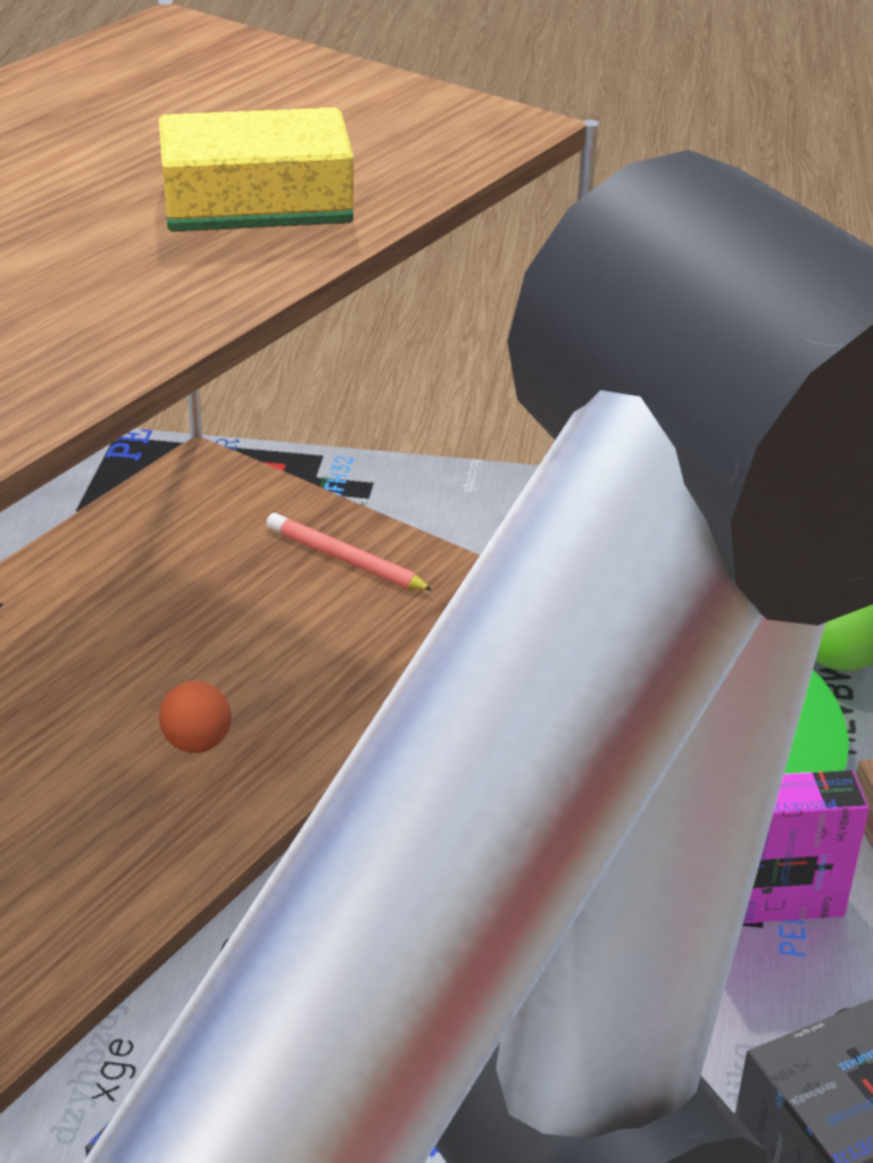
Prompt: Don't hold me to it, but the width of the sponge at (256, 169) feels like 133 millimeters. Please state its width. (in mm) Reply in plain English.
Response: 86 millimeters

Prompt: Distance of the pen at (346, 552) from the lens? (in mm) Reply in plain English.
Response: Around 1149 millimeters.

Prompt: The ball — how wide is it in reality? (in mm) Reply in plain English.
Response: Approximately 38 millimeters.

